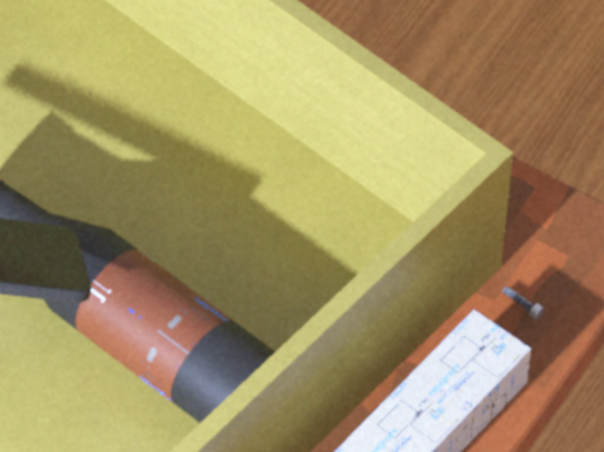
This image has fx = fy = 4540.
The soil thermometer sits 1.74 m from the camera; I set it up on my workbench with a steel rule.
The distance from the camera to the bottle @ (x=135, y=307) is 2.65 m.
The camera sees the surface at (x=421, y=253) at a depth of 2.62 m.
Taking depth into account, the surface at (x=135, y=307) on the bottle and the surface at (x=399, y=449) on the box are 0.18 m apart.
